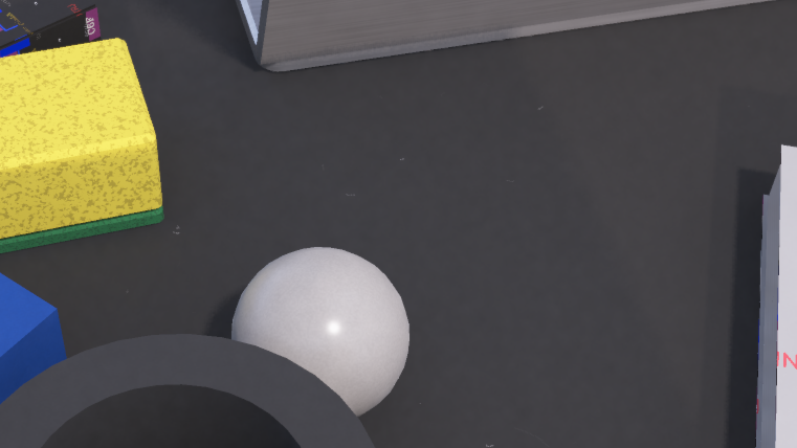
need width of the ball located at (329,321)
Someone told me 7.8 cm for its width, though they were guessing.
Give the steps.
Depth ≈ 40.3 cm
Endpoints: (256, 273), (404, 364)
Size in pixels = √((404 − 256)² + (364 − 273)²) = 174 px
Focal length ≈ 1380 px
Actual size = depth × size in pixels ÷ focal length = 40.3 × 174 ÷ 1380 = 5.1 cm
